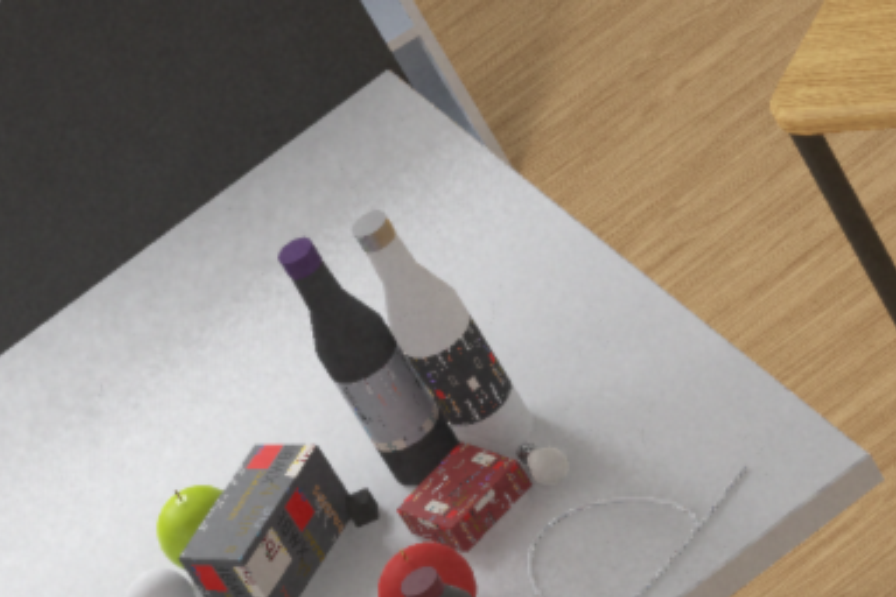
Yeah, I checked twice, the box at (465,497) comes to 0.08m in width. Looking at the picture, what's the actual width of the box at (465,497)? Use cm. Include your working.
Real span = 8.0 cm (as stated)
Answer: 8.0 cm
